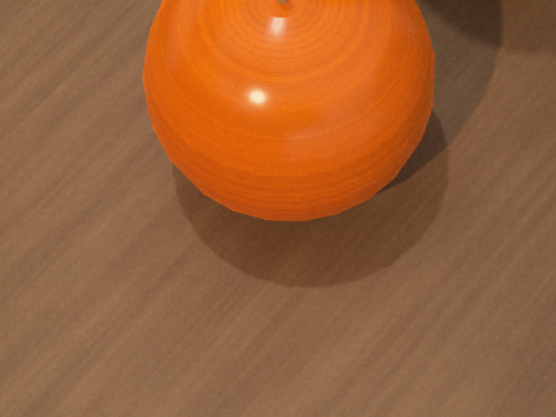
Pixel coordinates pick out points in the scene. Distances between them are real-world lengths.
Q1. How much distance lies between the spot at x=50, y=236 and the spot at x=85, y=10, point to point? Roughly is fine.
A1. Somewhere around 0.06 metres.

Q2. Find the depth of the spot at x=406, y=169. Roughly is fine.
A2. 0.35 metres or so.

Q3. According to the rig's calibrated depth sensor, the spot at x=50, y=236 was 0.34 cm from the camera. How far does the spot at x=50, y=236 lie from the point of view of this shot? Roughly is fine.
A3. 0.34 cm can't be right. It looks like about 0.34 metres.

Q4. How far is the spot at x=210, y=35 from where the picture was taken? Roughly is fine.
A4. 0.3 metres.

